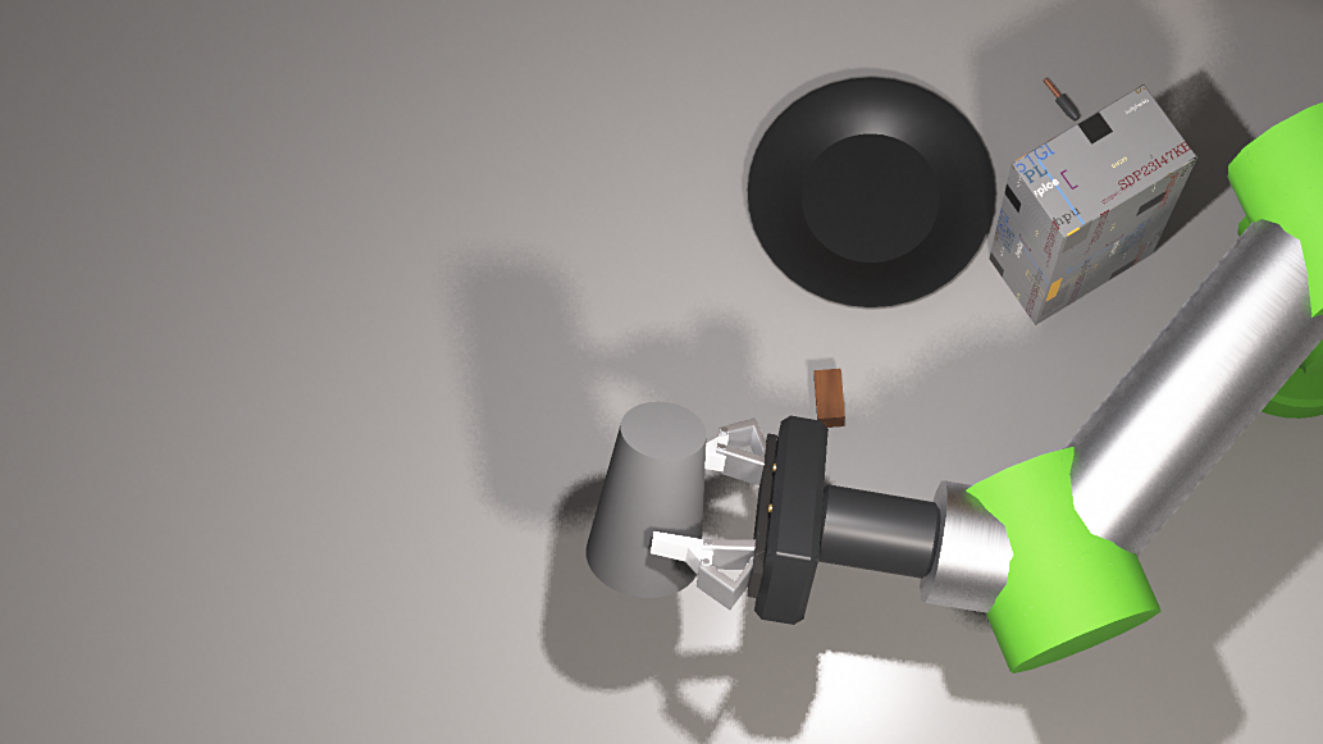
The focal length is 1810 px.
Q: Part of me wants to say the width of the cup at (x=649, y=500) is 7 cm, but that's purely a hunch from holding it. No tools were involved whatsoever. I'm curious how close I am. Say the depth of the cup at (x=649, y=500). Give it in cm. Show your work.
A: Real span ≈ 5.7 cm
Endpoints: (601, 493), (702, 506)
Apparent span = √((702 − 601)² + (506 − 493)²) = 102 px
Depth = focal length × real span / apparent span = 1810 × 5.7 / 102 = 101.1 cm
